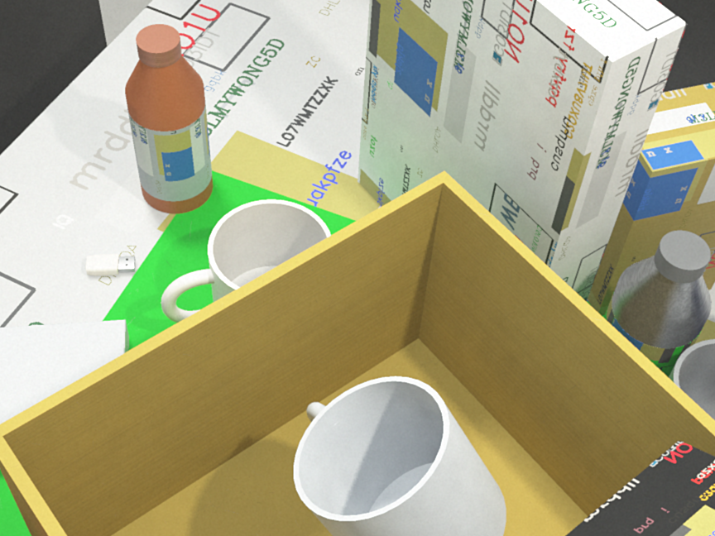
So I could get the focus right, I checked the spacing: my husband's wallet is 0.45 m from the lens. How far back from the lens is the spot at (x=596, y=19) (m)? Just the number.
0.576
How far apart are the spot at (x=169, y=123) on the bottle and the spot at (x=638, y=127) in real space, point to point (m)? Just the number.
0.327
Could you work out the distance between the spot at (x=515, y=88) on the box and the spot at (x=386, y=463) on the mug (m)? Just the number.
0.233
